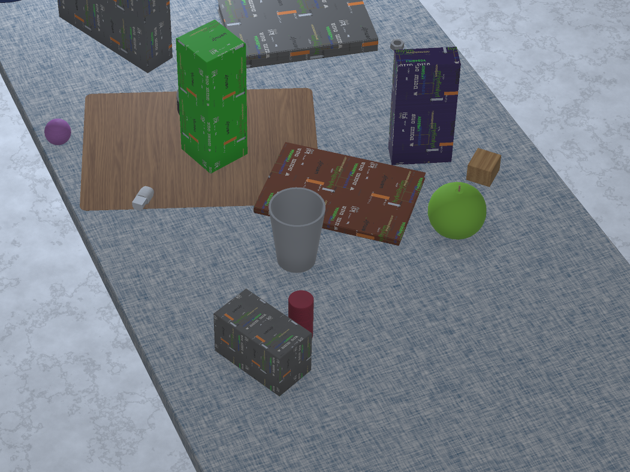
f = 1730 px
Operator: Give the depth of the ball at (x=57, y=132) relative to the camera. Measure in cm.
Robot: 256 centimetres
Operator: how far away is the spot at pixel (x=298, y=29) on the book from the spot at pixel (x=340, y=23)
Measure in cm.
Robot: 7 centimetres
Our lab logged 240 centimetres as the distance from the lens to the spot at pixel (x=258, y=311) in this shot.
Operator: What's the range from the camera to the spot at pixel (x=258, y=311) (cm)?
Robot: 240 centimetres
